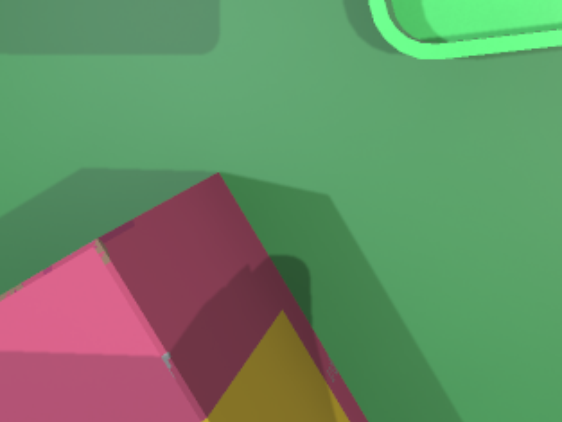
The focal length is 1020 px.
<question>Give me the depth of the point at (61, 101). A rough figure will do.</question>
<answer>About 24 cm.</answer>
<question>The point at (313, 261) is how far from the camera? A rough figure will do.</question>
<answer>About 23 cm.</answer>
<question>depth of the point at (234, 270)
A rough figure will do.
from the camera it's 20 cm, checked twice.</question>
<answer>20 cm.</answer>
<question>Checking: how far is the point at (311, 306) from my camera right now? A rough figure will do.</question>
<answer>About 23 cm.</answer>
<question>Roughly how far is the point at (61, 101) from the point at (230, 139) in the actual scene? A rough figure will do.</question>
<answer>About 4 cm.</answer>
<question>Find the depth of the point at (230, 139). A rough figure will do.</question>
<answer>About 22 cm.</answer>
